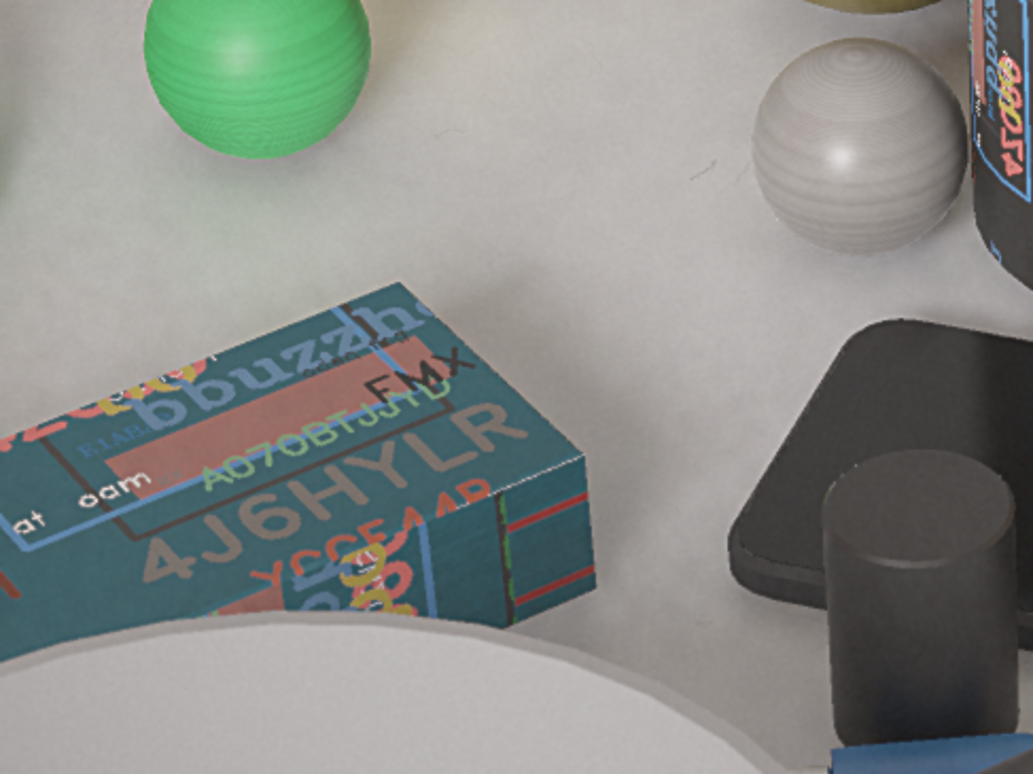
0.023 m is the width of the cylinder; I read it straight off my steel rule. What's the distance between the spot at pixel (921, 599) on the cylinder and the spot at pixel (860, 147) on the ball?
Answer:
around 0.107 m
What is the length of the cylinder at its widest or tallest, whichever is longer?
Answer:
around 0.036 m
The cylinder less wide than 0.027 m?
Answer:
yes
